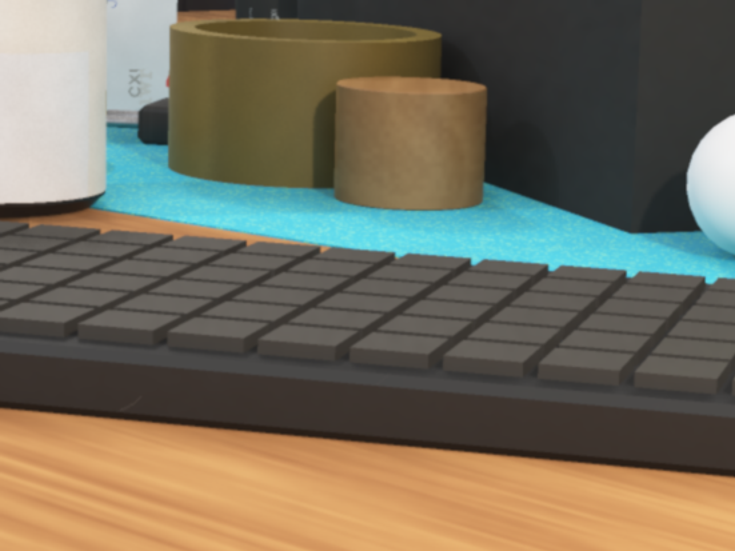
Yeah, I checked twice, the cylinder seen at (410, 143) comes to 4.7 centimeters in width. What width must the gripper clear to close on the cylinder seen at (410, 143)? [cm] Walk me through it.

Real size = 4.7 cm (your figure)
No estimate is needed, so the answer is 4.7 cm.
